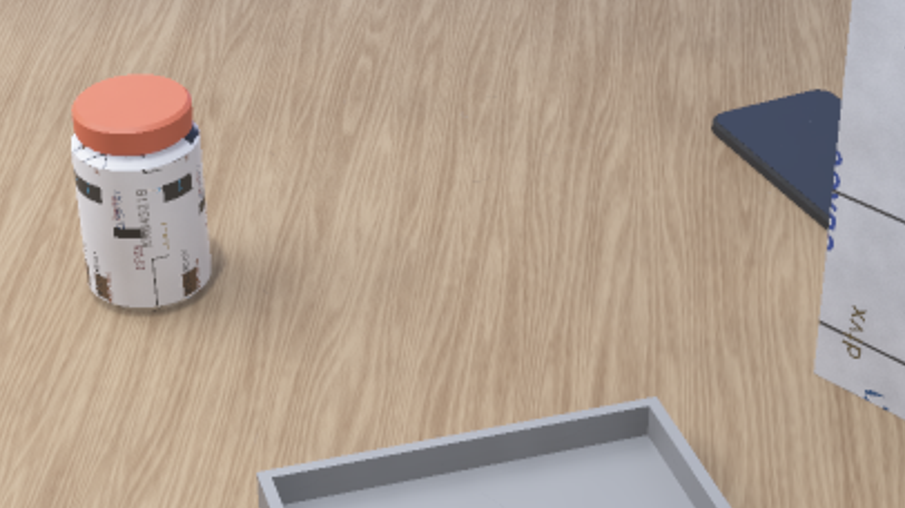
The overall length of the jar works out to 11cm.
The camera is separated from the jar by 103cm.
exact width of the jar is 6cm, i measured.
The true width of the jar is 6cm.
